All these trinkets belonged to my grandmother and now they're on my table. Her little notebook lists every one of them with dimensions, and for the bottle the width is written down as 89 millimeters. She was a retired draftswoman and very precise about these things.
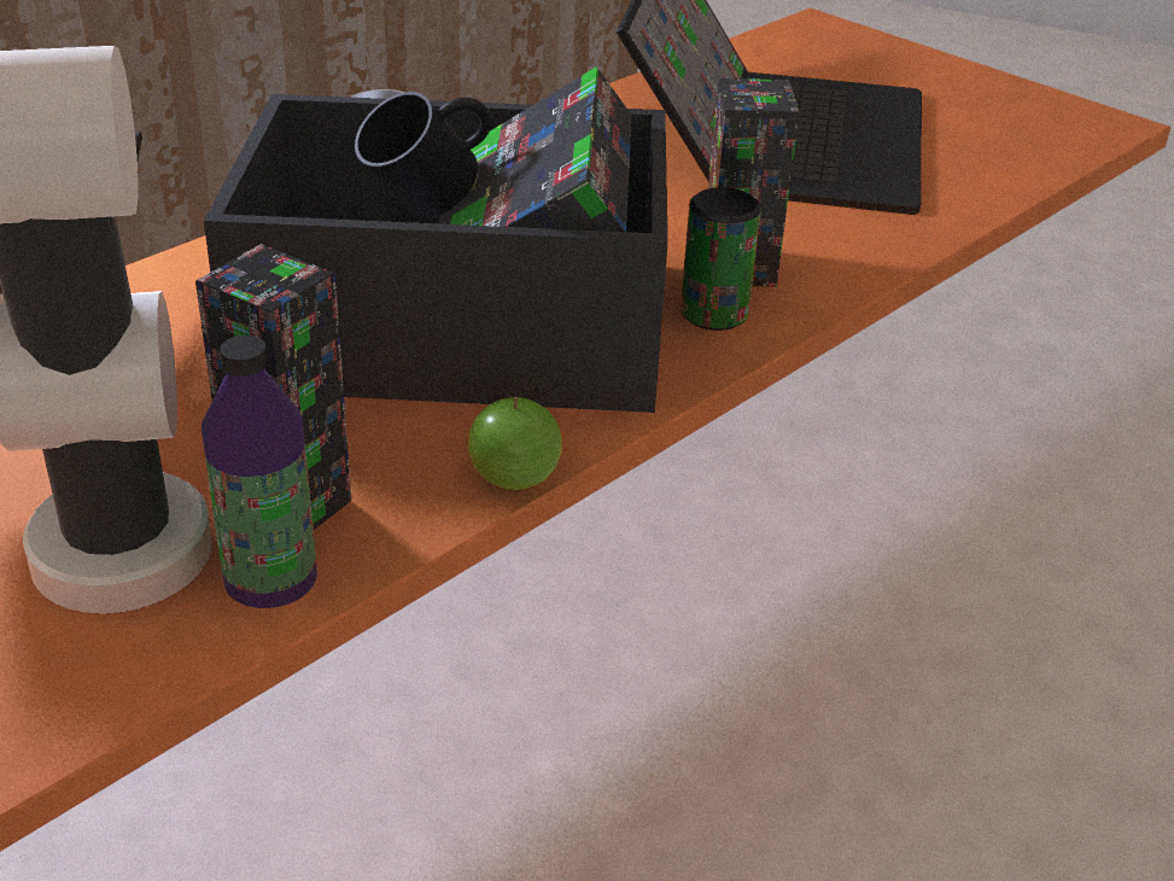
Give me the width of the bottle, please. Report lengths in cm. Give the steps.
Physical size ~ 8.9 cm, as given
Answer: 8.9 cm
